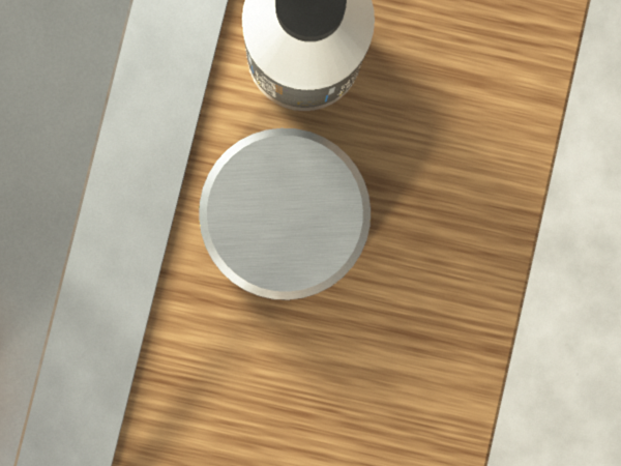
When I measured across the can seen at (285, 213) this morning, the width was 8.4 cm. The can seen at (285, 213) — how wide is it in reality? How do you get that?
Physical size = 8.4 cm (given)
There's nothing to calculate: the width is 8.4 cm.
